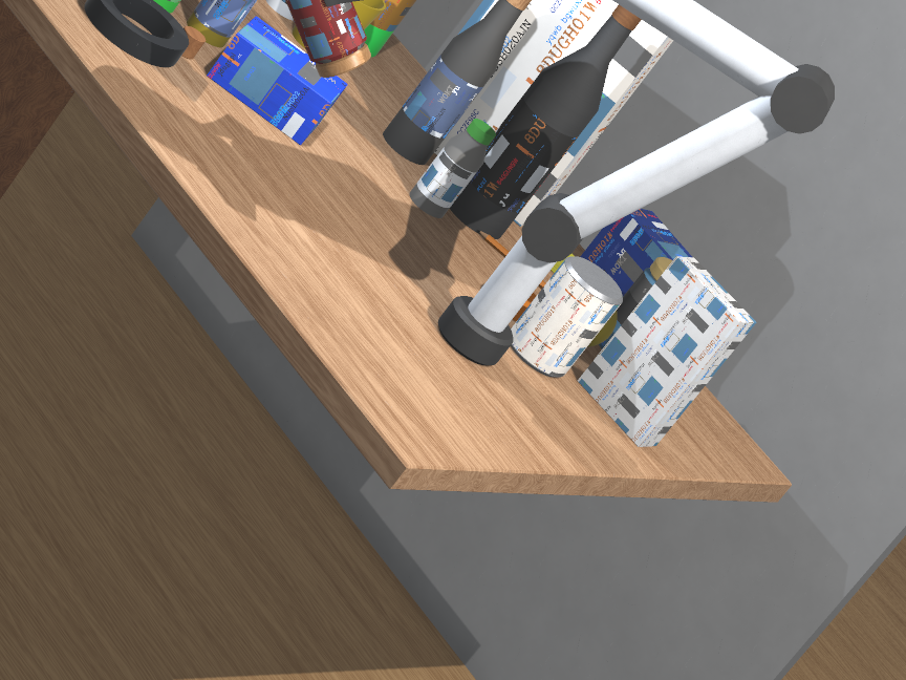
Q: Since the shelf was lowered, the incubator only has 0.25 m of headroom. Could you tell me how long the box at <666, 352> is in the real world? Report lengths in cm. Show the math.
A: Depth ≈ 299.9 cm
Edge pixels: (611, 418), (720, 284)
Size in the image = √((720 - 611)² + (418 - 284)²) = 173 px
Focal length ≈ 2890 px
True size = depth · size in the image / focal length = 299.9 · 173 / 2890 = 18.0 cm
